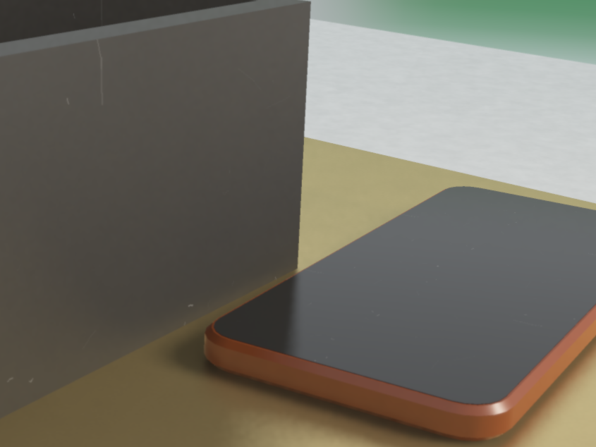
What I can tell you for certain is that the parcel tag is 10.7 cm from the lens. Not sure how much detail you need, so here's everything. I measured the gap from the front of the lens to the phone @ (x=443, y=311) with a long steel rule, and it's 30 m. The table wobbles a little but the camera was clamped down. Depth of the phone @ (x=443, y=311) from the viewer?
Roughly 29.9 cm. The 30 m figure must have the wrong number or unit.

